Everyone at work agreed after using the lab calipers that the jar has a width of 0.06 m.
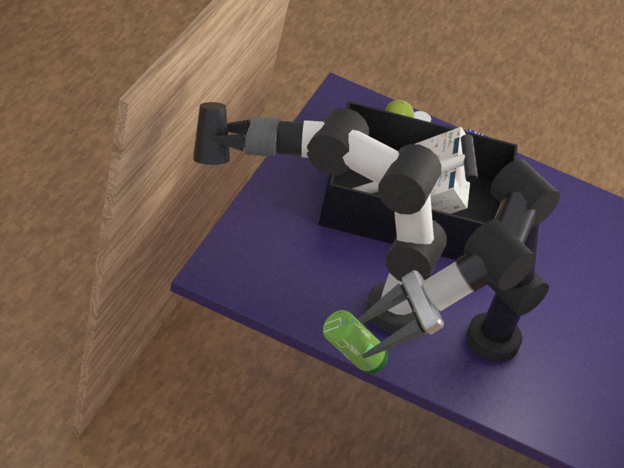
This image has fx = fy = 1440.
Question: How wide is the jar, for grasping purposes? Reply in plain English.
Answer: I'll go with the given 0.06 m.

